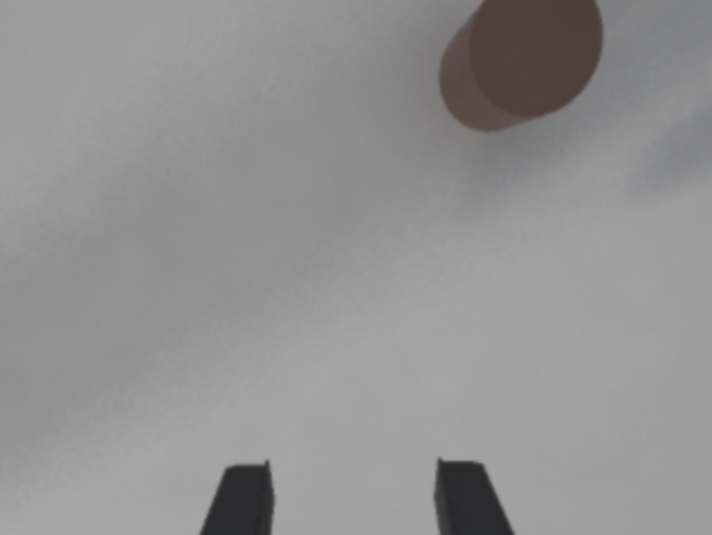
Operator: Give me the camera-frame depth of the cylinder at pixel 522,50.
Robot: ~111 mm
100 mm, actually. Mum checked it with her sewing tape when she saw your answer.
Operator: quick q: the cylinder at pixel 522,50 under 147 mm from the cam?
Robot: yes
